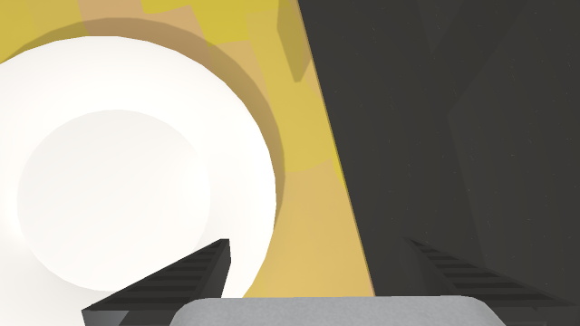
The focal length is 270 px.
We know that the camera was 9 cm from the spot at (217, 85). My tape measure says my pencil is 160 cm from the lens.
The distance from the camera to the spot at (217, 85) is 9 cm.
